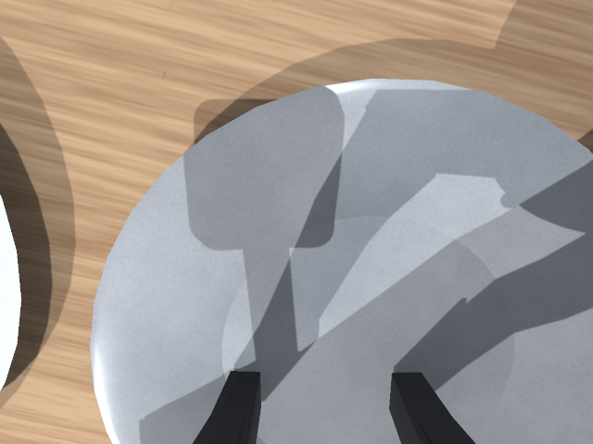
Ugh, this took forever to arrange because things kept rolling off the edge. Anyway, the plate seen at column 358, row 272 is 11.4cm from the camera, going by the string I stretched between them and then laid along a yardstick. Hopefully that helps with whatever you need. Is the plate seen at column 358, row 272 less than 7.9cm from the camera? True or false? false
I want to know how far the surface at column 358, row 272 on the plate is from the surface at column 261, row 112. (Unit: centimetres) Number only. 6.1
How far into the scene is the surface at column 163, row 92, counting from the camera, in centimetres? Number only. 10.7
